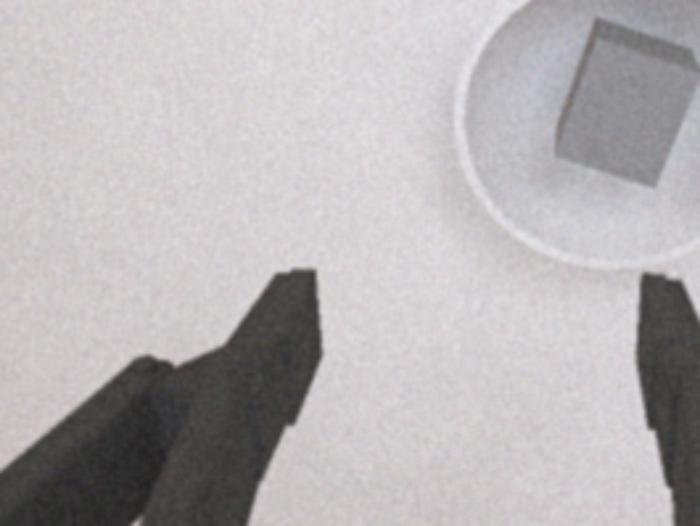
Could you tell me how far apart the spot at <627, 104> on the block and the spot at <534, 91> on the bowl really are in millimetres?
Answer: 41 mm
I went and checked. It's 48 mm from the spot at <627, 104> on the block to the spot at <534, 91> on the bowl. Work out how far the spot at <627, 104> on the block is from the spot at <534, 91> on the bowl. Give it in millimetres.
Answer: 48 mm
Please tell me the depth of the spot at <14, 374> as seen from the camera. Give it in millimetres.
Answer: 429 mm
